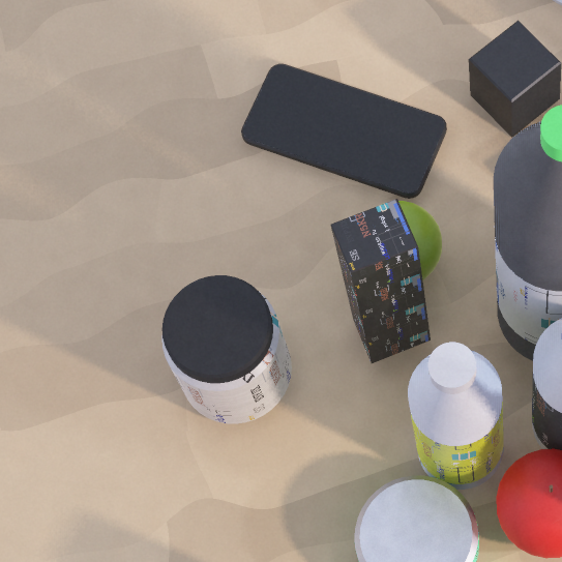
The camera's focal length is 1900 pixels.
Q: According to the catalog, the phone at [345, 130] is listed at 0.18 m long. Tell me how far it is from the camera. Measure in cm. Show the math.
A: Physical span ≈ 18.0 cm (given)
Edge pixels: (255, 101), (434, 160)
Span in the image = √((434 - 255)² + (160 - 101)²) = 188 px
Distance from the camera = focal length · physical span / span in the image = 1900 · 18.0 / 188 = 181.9 cm
